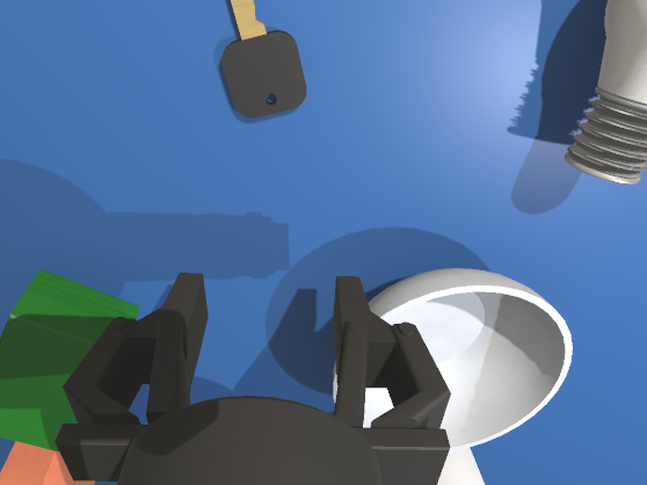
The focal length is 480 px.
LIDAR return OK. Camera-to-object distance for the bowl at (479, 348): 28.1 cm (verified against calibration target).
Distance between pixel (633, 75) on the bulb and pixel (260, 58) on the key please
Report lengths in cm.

13.6

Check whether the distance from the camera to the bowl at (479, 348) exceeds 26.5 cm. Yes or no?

Yes

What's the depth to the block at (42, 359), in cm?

21.5

